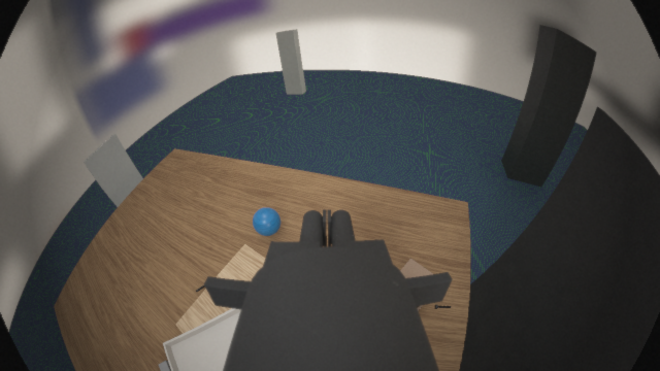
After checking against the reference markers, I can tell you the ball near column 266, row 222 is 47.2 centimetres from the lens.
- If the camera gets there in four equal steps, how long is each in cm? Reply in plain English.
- That would be 11.8 cm.
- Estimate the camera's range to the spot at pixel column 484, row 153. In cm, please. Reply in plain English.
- Depth: 223.5 cm.
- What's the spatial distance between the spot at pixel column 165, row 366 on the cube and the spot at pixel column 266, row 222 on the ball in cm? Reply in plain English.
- It comes to 41.5 cm.
